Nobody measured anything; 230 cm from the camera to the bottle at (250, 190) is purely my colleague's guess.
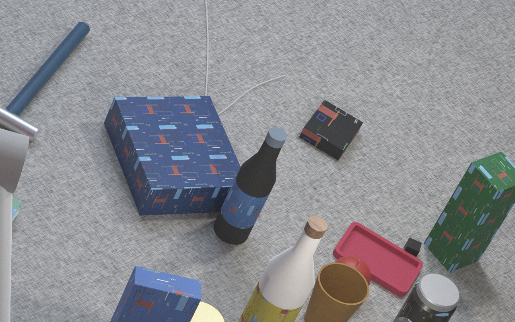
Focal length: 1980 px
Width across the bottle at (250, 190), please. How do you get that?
Depth ≈ 314.2 cm
Endpoints: (236, 177), (269, 193)
Size in the image = √((269 - 236)² + (193 - 177)²) = 37 px
Physical size = depth · size in the image / focal length = 314.2 · 37 / 1980 = 5.9 cm
